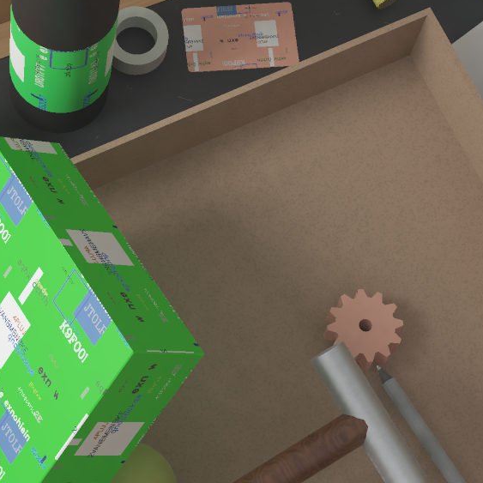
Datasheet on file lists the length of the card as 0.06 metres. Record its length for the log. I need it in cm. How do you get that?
Physical span: about 6.0 cm, as given
So the length is 6.0 cm.
